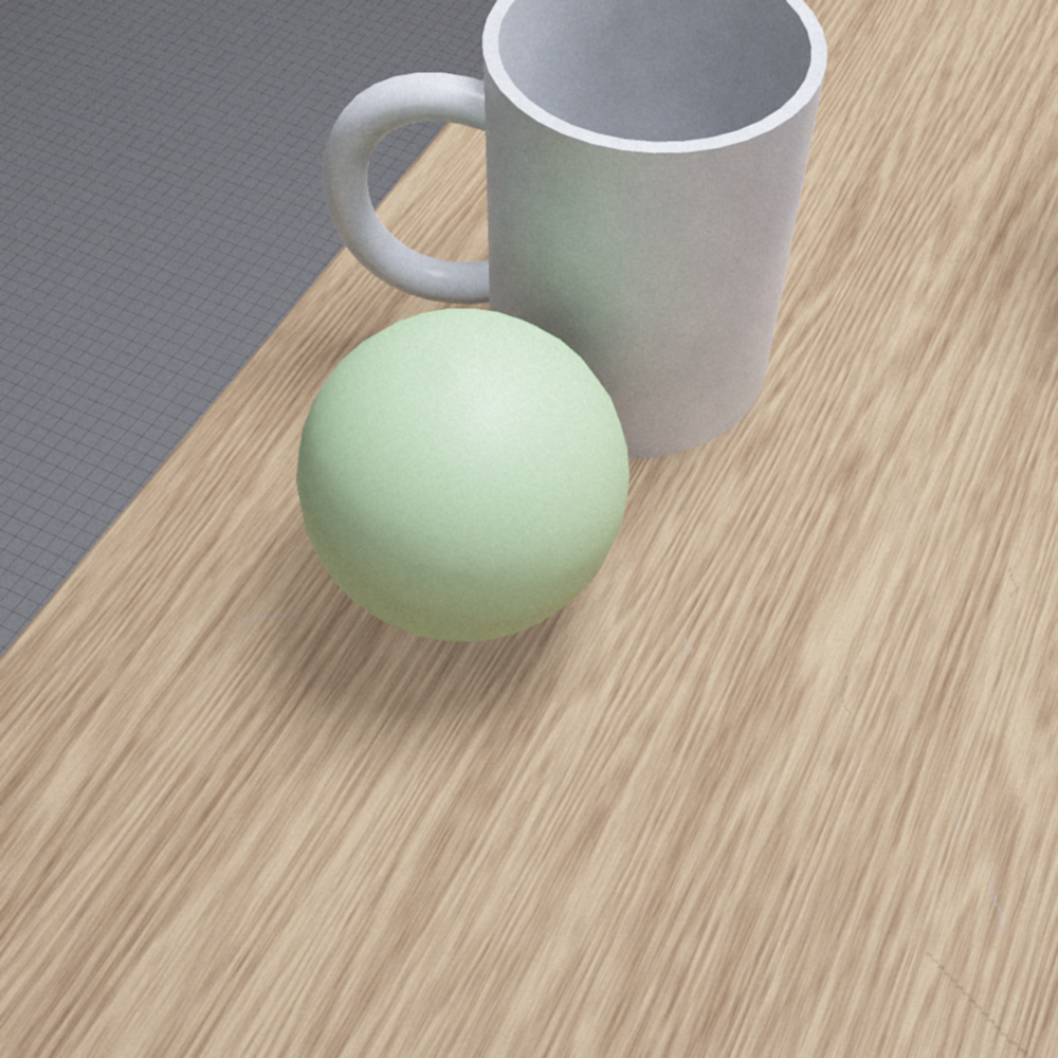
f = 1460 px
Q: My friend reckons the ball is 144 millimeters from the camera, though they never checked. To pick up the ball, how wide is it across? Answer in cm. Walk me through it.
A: Distance: about 28.4 cm
Edges: (315, 398), (608, 551)
Apparent size = sqrt((608 - 315)^2 + (551 - 398)^2) = 331 px
Physical size = distance * apparent size / focal length = 28.4 * 331 / 1460 = 6.4 cm
